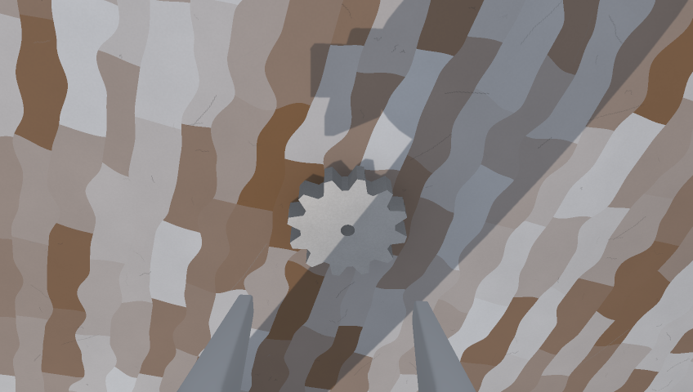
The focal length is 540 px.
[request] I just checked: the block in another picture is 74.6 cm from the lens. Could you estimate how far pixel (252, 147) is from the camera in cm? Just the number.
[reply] 23
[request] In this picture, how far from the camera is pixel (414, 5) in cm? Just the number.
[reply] 19.9
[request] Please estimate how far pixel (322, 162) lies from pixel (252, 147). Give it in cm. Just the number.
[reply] 3
